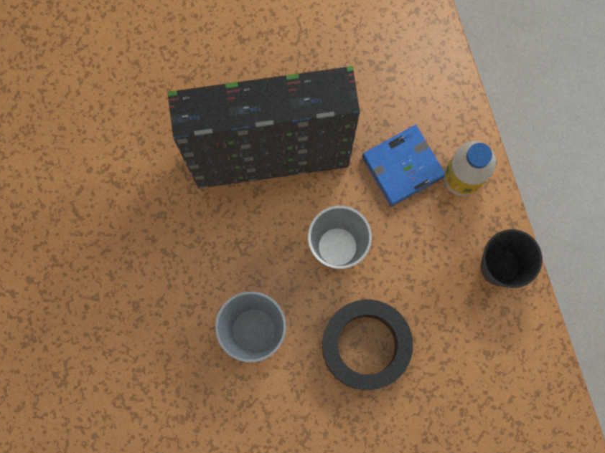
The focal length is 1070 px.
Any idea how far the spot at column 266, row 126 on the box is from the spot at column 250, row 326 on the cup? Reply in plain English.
In the real scene, the spot at column 266, row 126 on the box and the spot at column 250, row 326 on the cup are separated by 0.343 m, point to point.

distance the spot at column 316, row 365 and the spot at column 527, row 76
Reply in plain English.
The segment joining the spot at column 316, row 365 and the spot at column 527, row 76 has a length of 1.033 m.

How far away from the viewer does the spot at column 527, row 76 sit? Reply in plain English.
Along the camera's viewing axis, the spot at column 527, row 76 is 2.199 m out.

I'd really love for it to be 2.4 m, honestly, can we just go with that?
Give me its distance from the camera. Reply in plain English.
In camera coordinates, the spot at column 527, row 76 has a depth of 2.199 m.

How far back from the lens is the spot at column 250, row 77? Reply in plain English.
The camera is separated from the spot at column 250, row 77 by 1.465 m.

